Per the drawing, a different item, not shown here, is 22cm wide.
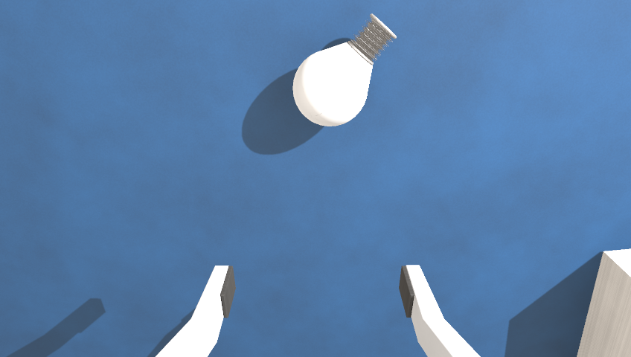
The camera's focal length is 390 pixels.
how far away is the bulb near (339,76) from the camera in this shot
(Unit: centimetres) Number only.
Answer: 17.7
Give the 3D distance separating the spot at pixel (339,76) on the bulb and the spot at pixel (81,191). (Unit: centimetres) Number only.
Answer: 18.1
